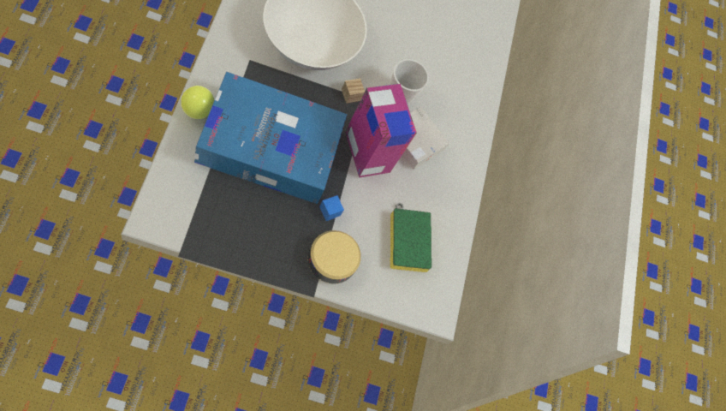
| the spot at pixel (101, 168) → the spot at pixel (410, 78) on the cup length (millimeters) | 1031 |
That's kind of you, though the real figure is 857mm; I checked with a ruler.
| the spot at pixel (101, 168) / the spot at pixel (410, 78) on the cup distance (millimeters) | 857 |
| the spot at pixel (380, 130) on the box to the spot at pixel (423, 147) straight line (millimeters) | 148 |
